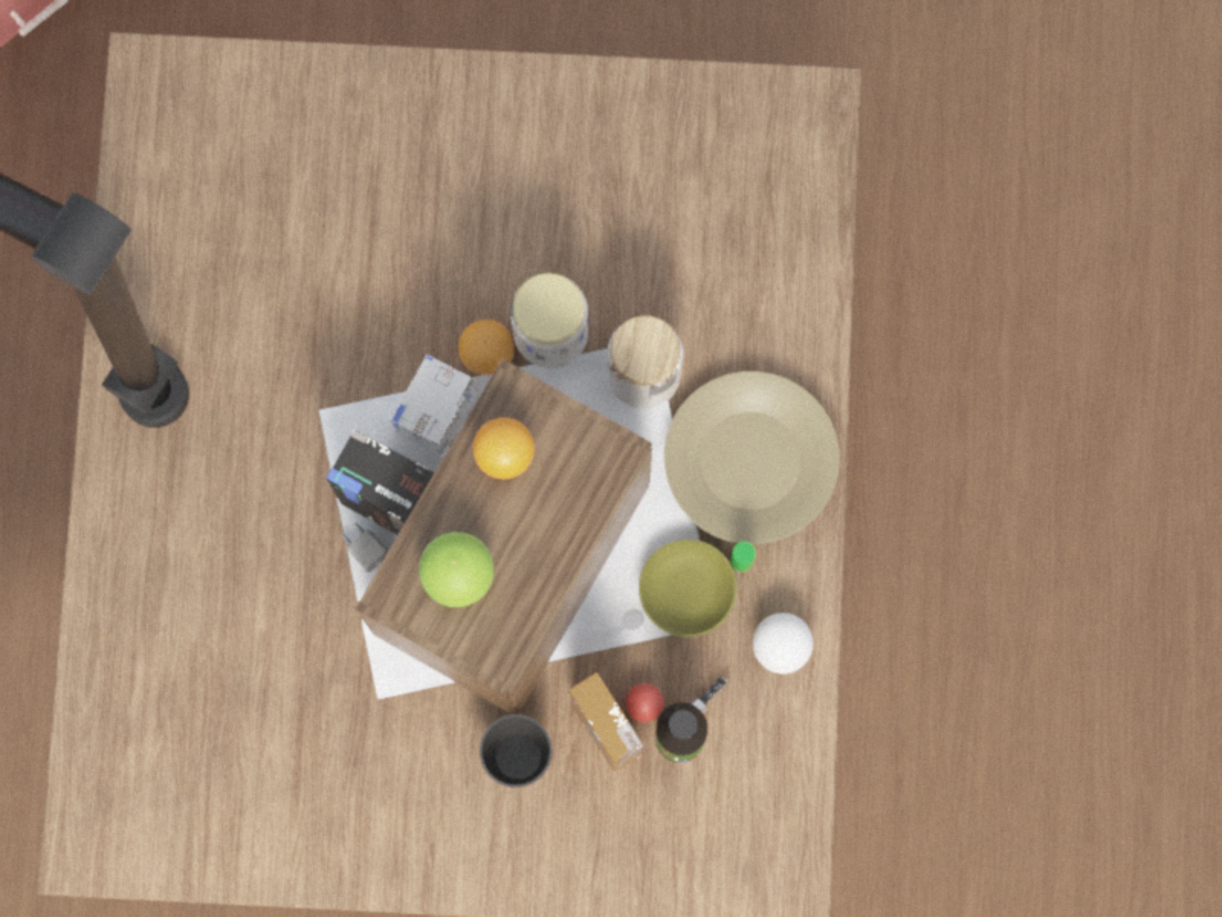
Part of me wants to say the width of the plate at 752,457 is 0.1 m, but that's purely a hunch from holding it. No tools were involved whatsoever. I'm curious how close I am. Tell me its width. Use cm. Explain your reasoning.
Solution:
Distance ≈ 326.8 cm
Edge pixels: (665, 457), (837, 457)
Size in the image = 837 - 665 = 172 px
Focal length ≈ 2880 px
Physical size = distance · size in the image / focal length = 326.8 · 172 / 2880 = 19.5 cm
